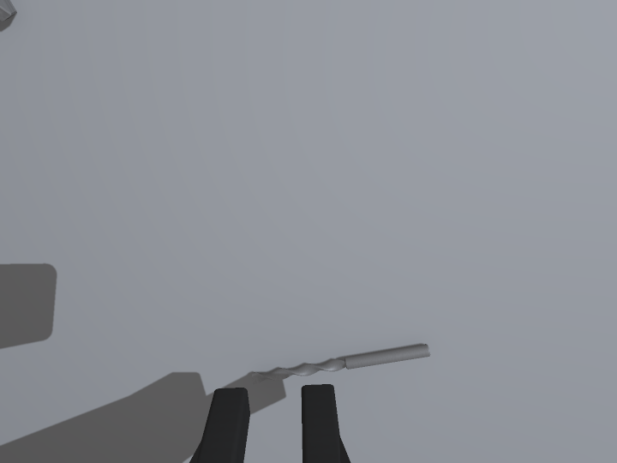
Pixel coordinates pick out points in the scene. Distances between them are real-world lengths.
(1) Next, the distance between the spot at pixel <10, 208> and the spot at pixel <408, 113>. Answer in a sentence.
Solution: I'd say 14.1 cm.
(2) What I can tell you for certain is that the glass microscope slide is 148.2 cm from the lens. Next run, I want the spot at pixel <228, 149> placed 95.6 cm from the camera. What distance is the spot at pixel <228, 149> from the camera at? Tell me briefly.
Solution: Somewhere near 10.7 cm.
